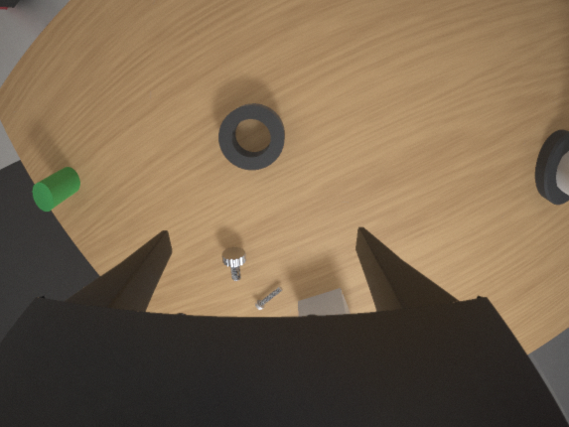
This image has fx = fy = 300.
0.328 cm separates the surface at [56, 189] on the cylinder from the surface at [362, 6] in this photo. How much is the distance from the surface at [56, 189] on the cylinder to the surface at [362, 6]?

It looks closer to 0.328 meters, so I'd double-check that 0.328 cm.

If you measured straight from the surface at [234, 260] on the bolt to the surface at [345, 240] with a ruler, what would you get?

Approximately 0.112 meters

